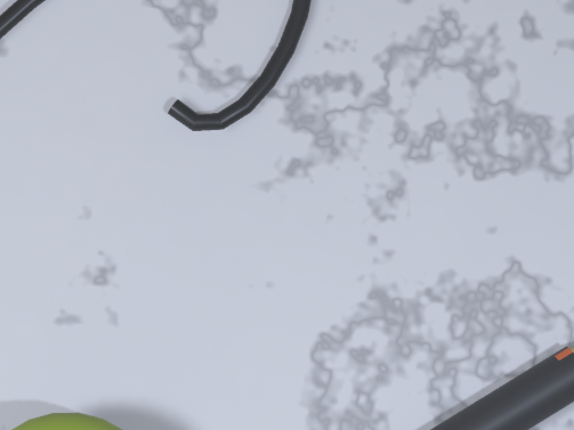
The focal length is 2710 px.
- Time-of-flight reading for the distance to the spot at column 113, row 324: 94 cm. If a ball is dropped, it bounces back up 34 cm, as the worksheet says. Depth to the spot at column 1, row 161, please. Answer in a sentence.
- The spot at column 1, row 161 is at a depth of 94.9 cm.
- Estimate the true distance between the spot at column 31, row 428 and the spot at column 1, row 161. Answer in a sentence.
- Going straight from the spot at column 31, row 428 to the spot at column 1, row 161 covers 10.9 cm.
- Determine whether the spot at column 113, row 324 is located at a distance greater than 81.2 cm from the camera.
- yes
